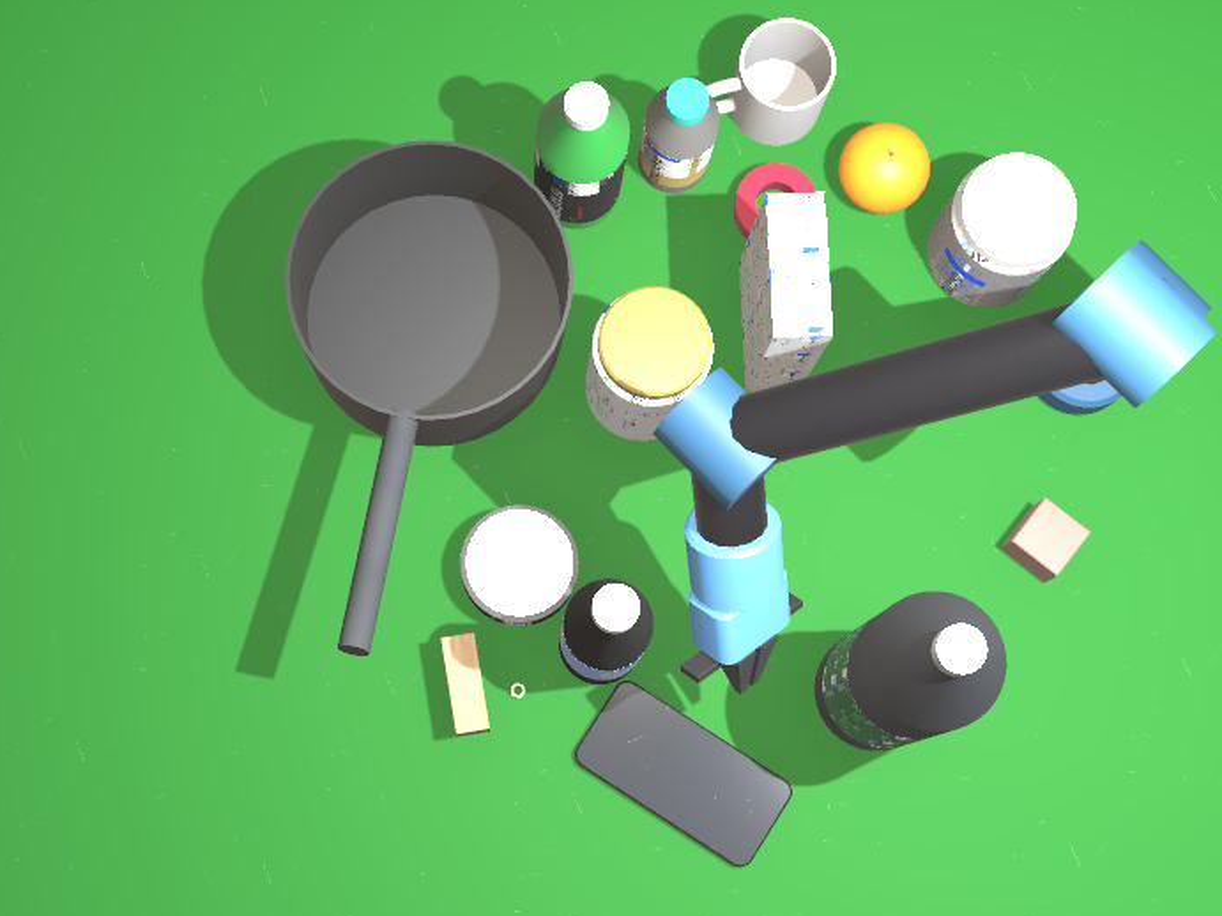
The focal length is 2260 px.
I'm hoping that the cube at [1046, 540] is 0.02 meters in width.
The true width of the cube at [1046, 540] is 0.04 meters.
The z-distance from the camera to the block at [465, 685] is 1.6 meters.
